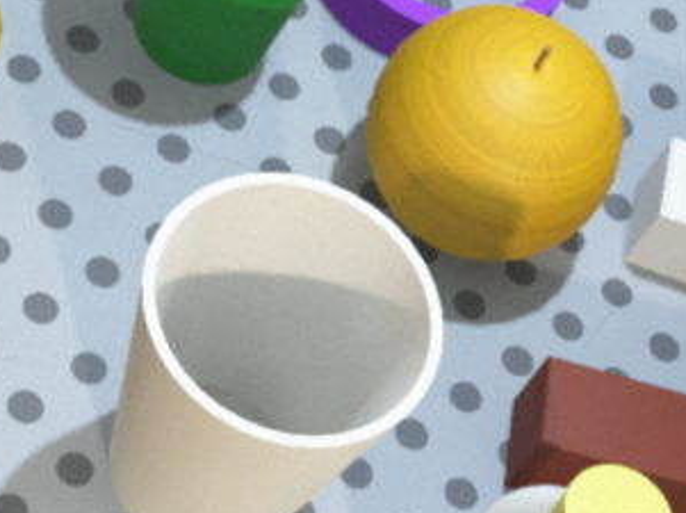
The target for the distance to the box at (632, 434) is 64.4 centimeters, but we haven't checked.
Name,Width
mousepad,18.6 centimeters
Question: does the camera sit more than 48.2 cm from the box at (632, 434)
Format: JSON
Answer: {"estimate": true}

